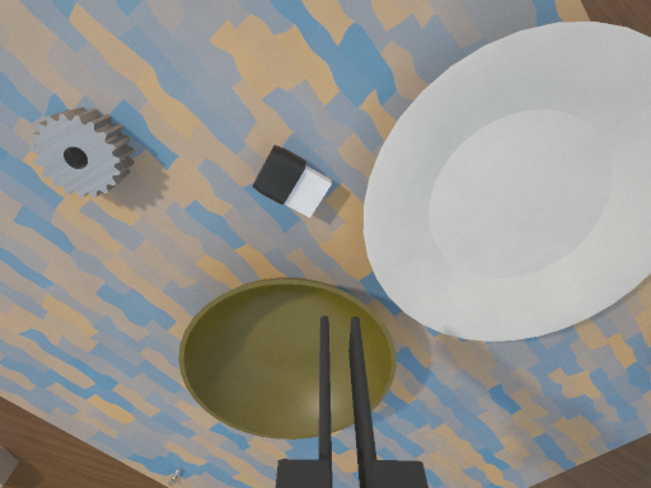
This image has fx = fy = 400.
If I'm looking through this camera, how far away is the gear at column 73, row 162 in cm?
That's 20.2 centimeters.
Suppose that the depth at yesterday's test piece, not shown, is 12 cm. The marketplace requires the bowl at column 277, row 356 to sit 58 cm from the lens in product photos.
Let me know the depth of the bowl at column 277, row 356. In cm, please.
The depth is 28.1 centimeters.
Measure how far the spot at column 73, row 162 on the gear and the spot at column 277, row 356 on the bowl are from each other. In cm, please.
17.1 centimeters
